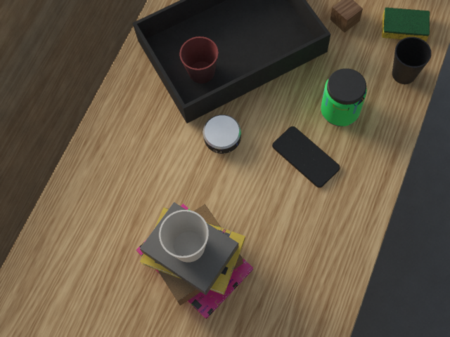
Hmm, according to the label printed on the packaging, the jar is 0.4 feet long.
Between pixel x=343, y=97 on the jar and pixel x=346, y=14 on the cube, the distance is 0.8 feet.
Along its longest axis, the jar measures 0.4 feet.
